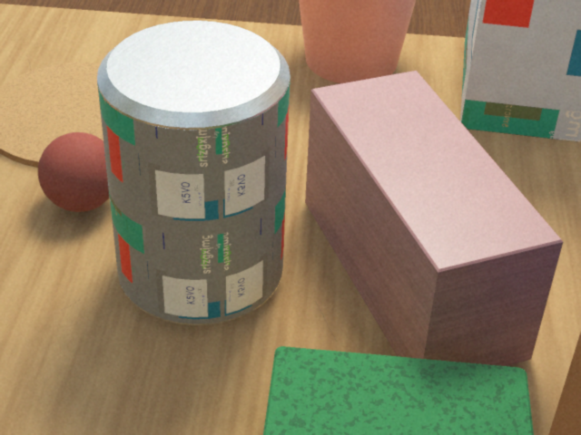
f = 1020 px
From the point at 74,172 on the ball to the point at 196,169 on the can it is 109 millimetres.
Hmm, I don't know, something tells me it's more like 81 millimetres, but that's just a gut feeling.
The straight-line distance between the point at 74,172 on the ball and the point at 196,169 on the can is 109 millimetres.
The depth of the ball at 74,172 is 465 millimetres.
